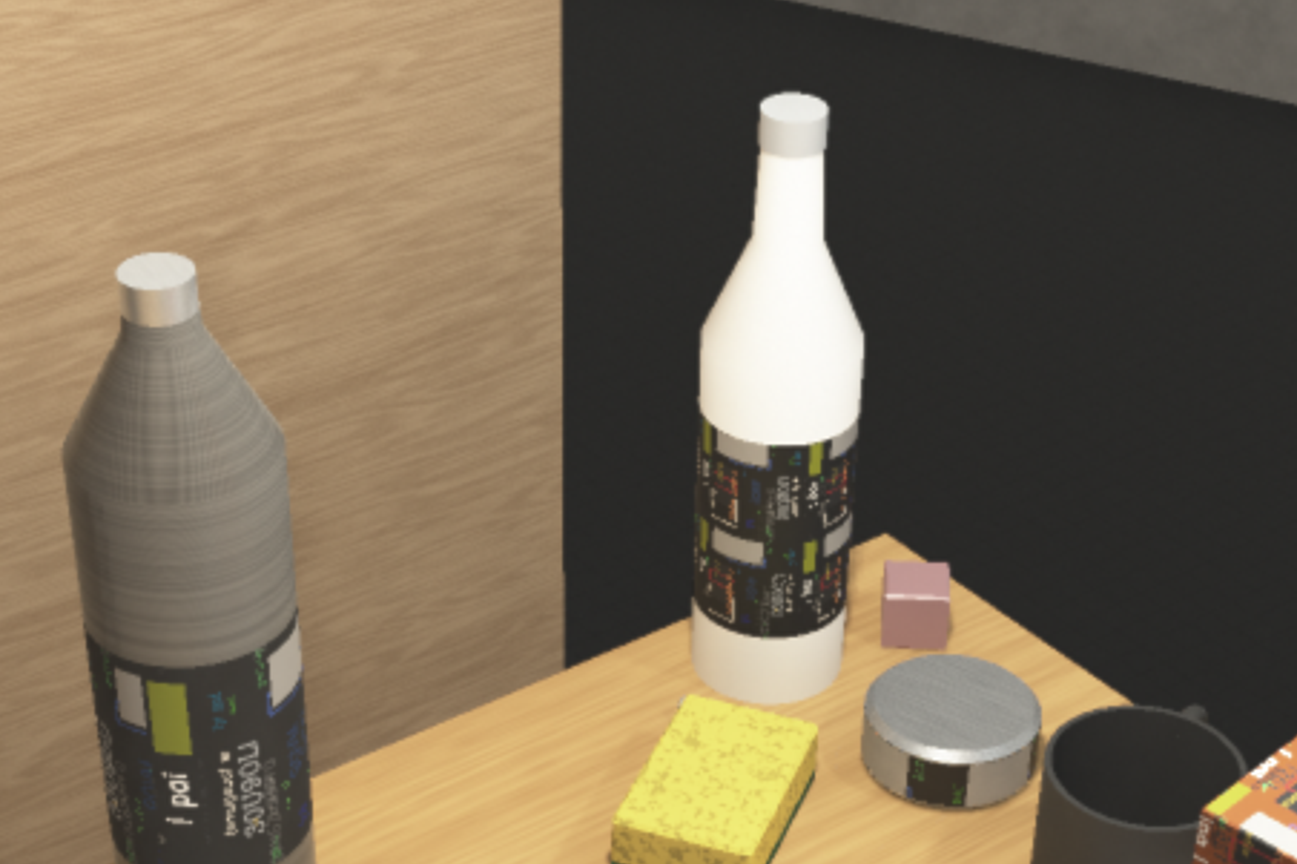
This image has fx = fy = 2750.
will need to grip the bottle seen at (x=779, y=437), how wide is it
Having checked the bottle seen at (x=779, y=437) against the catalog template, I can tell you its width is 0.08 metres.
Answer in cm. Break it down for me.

Real size = 8.0 cm, as given
No estimate is needed, so the answer is 8.0 cm.
